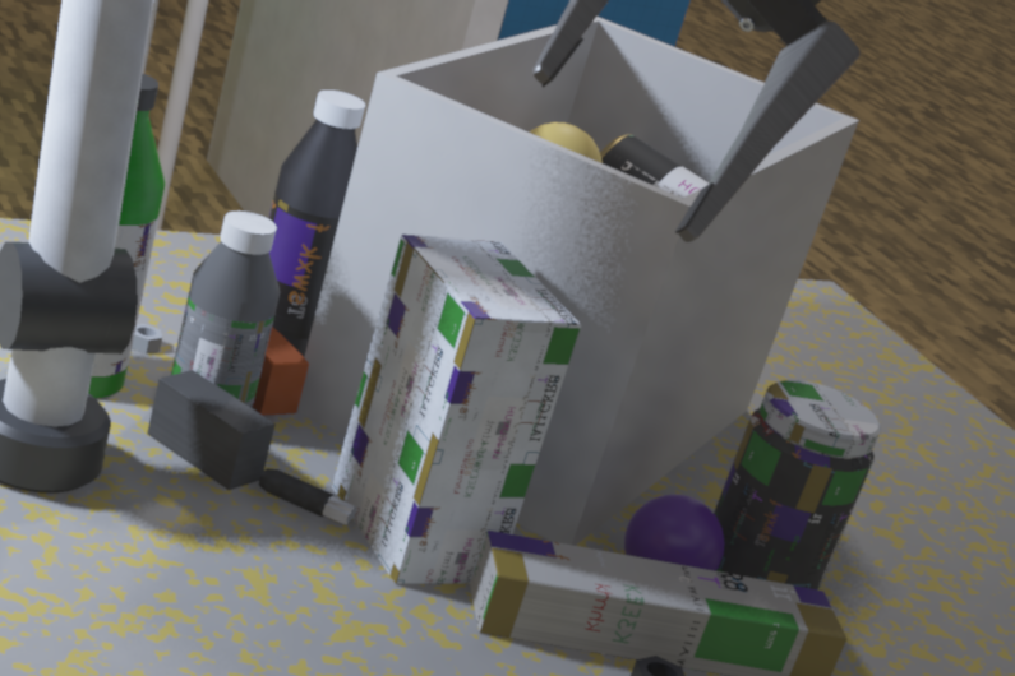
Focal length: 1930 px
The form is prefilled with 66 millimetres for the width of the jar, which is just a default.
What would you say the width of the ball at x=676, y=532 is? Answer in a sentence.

That'd be about 53 millimetres.

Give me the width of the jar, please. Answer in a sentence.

That'd be about 71 millimetres.

